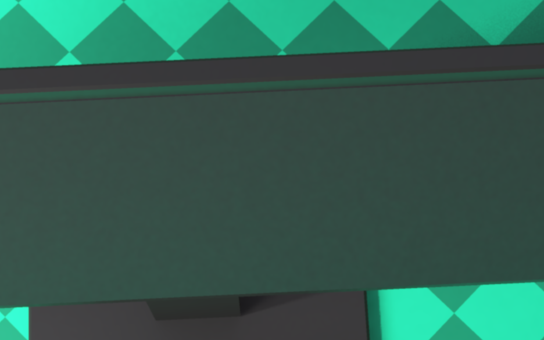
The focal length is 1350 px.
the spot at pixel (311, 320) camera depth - 87 cm
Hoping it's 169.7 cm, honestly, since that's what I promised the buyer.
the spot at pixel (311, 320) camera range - 87 cm
